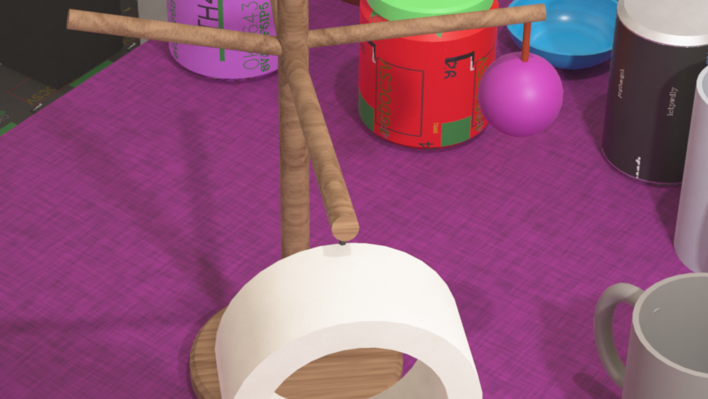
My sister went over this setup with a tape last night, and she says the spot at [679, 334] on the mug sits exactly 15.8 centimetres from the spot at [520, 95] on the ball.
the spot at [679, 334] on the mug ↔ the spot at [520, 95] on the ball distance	15.8 centimetres
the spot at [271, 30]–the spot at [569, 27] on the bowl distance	21.6 centimetres
